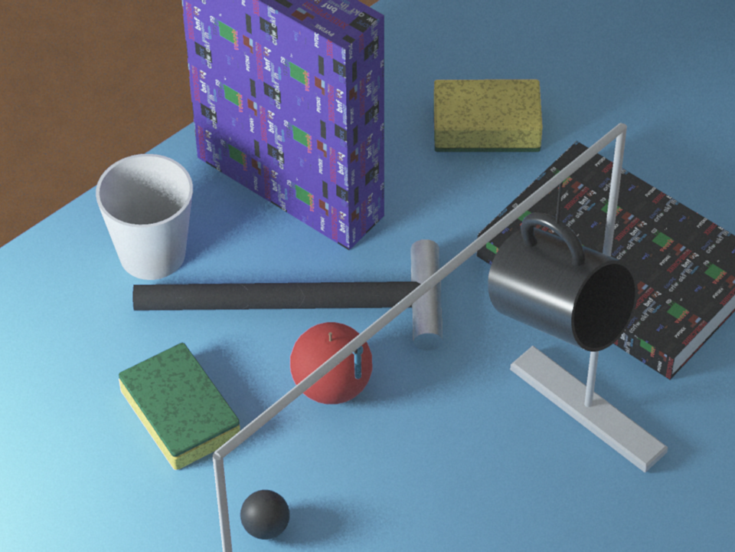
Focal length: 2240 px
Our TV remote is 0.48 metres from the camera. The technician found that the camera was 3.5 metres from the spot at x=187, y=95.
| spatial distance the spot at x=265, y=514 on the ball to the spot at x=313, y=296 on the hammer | 0.28 metres |
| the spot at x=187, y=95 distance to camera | 3.5 metres |
